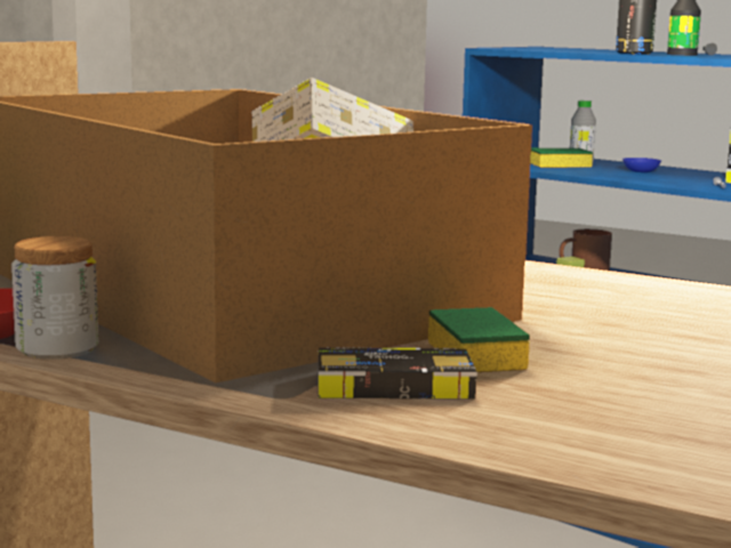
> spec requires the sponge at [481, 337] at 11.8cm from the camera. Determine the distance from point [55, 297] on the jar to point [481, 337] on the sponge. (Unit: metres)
0.411 m
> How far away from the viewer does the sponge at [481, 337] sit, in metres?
1.114 m
